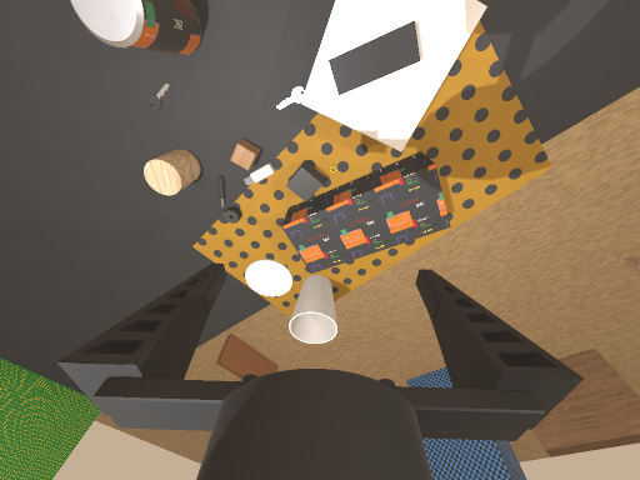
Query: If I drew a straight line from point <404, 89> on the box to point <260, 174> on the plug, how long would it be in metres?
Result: 0.238 m.
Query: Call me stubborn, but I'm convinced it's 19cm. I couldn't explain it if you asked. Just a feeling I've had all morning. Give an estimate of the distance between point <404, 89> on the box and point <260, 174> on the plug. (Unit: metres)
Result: 0.238 m.
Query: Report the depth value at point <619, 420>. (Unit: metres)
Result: 1.615 m.
